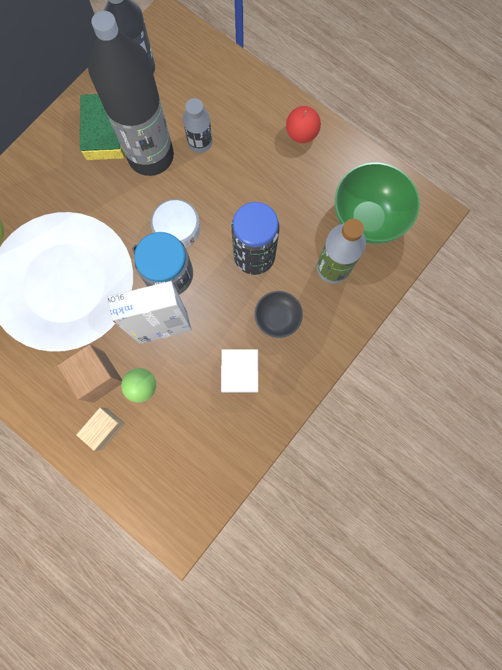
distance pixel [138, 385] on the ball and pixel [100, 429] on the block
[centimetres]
9.3 cm
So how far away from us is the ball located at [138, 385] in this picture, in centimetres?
80.3 cm
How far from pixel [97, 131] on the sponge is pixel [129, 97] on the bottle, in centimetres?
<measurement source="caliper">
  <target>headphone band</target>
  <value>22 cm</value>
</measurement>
22 cm
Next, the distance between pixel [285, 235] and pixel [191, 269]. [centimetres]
18.4 cm
